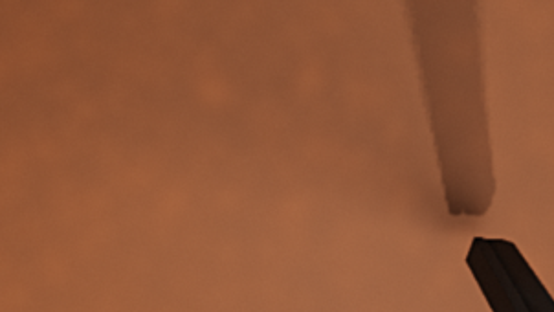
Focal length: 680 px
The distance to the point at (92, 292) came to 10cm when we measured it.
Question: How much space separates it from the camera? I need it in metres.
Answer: 0.1m

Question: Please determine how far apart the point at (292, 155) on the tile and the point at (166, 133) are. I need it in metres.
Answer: roughly 0.017m

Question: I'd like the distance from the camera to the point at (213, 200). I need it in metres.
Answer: roughly 0.094m

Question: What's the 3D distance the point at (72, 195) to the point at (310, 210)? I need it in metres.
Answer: roughly 0.033m

